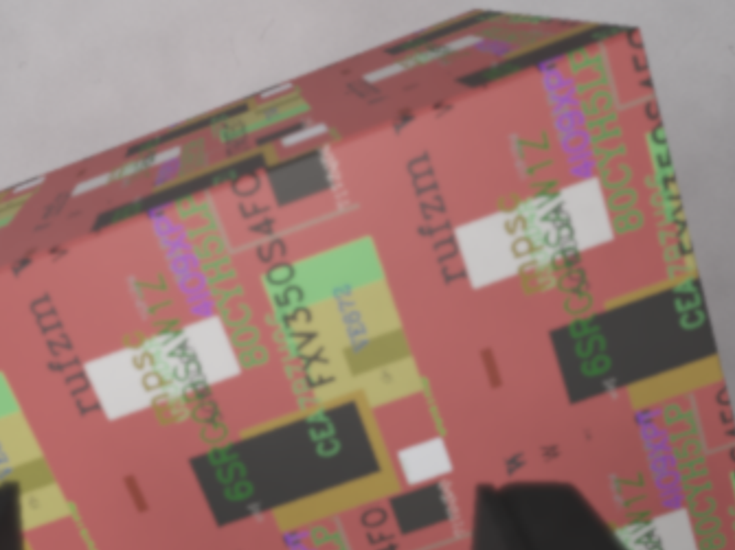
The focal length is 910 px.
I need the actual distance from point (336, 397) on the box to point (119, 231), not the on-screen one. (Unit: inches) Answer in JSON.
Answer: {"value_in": 1.8}
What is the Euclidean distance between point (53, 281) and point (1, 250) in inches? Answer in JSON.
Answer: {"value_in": 0.7}
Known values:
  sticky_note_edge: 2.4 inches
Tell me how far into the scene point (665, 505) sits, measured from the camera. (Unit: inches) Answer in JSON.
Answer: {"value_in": 6.8}
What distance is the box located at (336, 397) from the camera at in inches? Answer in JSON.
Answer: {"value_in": 6.1}
